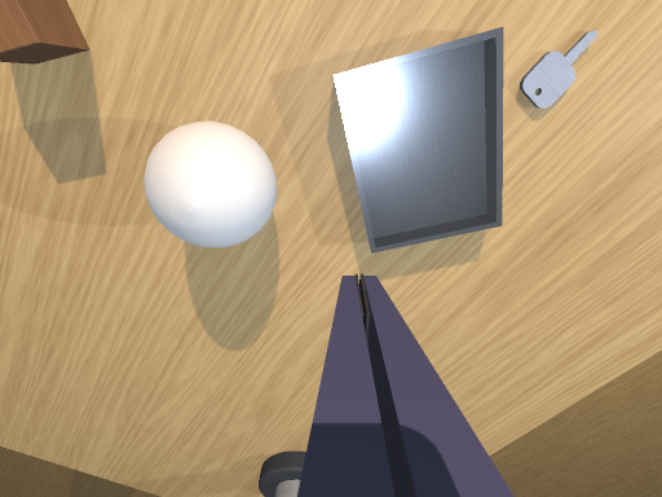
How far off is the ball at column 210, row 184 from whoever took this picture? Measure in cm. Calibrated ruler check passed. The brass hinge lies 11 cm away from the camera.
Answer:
It's about 14.9 cm away.
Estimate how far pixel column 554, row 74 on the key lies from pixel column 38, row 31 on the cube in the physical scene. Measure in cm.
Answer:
It's about 27.5 cm.
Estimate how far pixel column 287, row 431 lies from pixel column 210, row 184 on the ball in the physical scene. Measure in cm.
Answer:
Looks like 31.1 cm.
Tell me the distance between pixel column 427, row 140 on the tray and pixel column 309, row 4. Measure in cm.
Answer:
Close to 10.3 cm.
